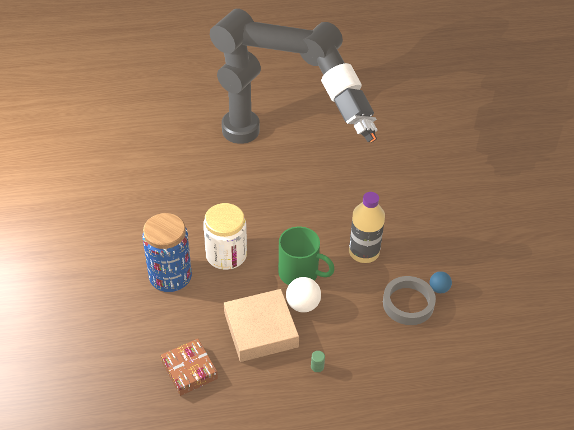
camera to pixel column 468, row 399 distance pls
Roughly 1.64 m.

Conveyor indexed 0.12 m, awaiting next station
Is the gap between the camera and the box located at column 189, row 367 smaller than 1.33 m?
no

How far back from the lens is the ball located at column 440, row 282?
Looks like 1.76 m.

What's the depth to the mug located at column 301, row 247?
About 1.82 m from the camera.

